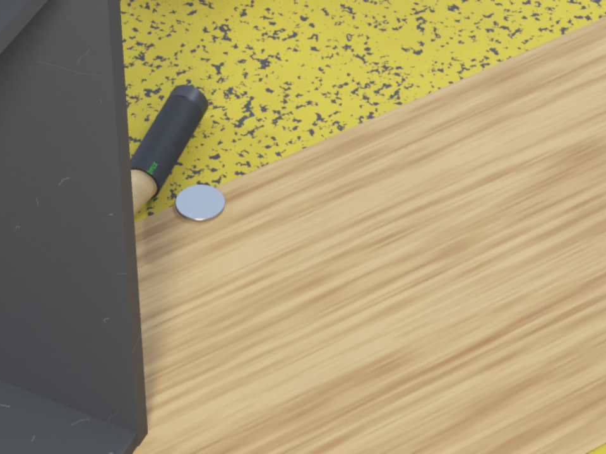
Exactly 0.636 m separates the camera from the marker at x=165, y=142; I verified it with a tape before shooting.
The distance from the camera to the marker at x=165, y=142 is 0.636 m.
